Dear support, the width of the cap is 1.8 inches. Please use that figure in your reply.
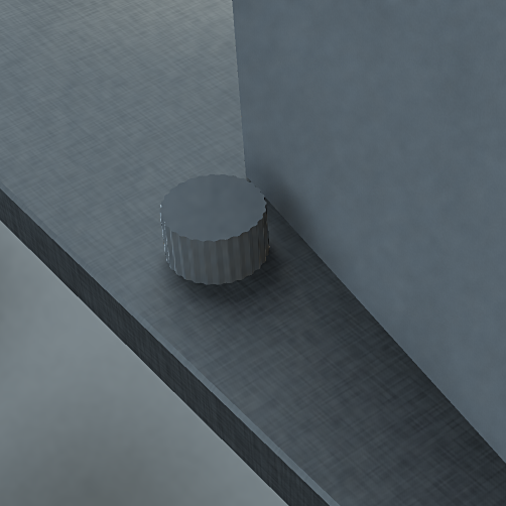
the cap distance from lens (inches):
22.8
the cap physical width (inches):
1.8
